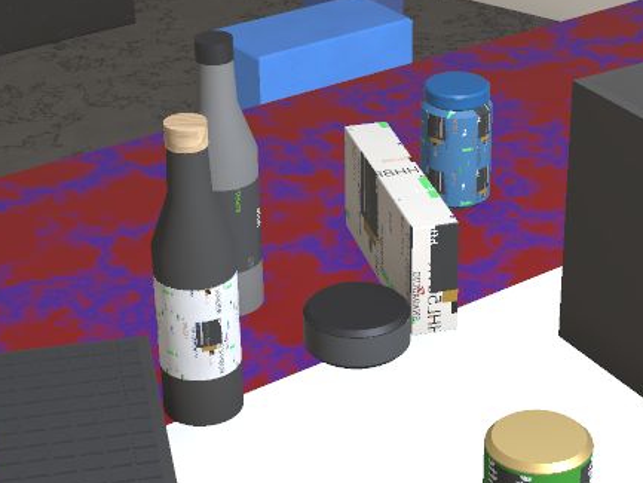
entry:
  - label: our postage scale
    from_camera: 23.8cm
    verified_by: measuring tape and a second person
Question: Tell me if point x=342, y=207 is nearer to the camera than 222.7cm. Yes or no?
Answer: Yes.

